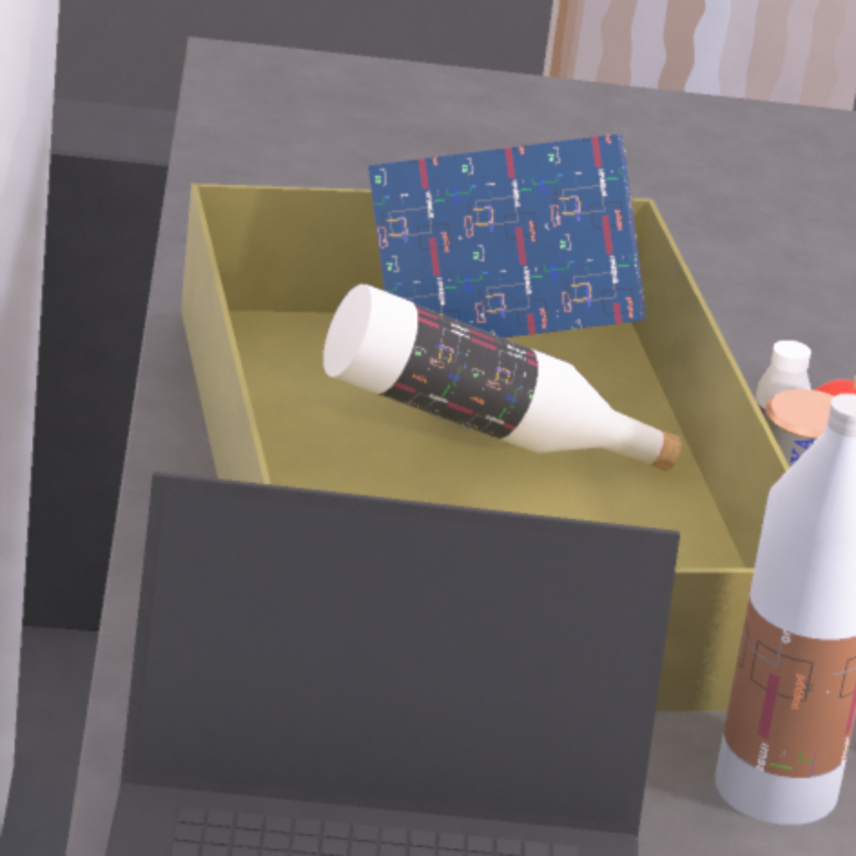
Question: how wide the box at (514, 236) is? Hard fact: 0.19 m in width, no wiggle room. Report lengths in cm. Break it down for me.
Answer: Actual size ≈ 19.0 cm (as stated)
So the width is 19.0 cm.
